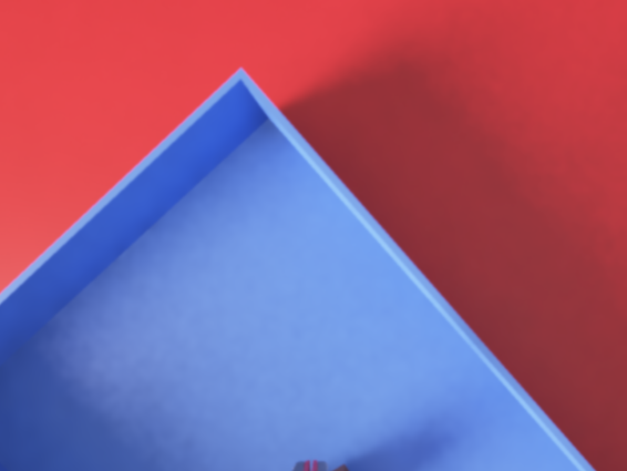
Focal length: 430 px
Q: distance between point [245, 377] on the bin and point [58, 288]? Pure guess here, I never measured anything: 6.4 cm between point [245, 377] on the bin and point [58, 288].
8.2 cm
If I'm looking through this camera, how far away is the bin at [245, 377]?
18.9 cm
